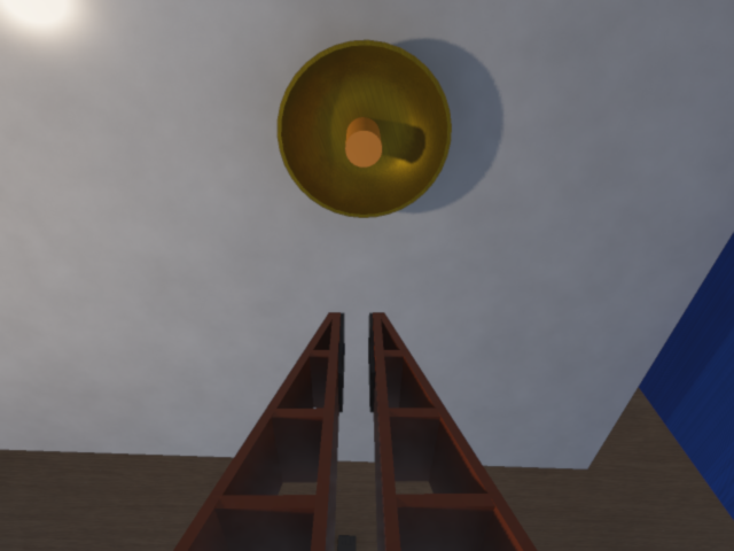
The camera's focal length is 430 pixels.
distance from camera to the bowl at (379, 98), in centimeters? roughly 31.3 cm
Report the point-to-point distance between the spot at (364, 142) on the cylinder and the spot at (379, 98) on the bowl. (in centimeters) roughly 4.5 cm
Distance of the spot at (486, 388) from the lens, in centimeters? roughly 49 cm
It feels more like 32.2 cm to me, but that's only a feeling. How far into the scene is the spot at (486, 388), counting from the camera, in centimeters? roughly 49 cm
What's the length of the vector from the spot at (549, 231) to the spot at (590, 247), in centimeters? roughly 4.4 cm
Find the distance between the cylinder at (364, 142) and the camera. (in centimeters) roughly 29.3 cm
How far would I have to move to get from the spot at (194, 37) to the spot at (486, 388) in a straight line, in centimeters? roughly 43.6 cm
